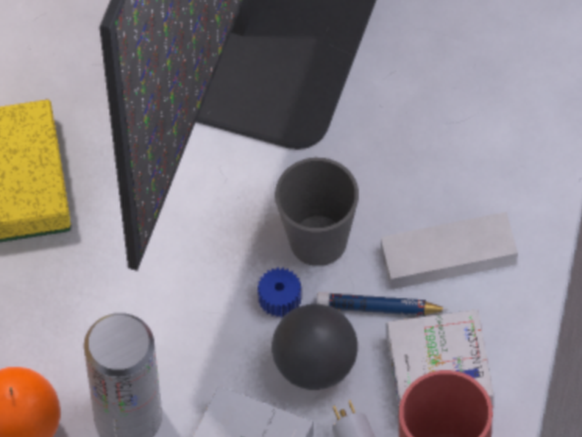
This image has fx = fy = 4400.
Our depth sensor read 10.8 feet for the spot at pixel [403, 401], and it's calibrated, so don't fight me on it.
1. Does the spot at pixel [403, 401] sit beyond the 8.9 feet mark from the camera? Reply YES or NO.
YES
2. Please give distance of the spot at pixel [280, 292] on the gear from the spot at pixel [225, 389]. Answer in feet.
0.3
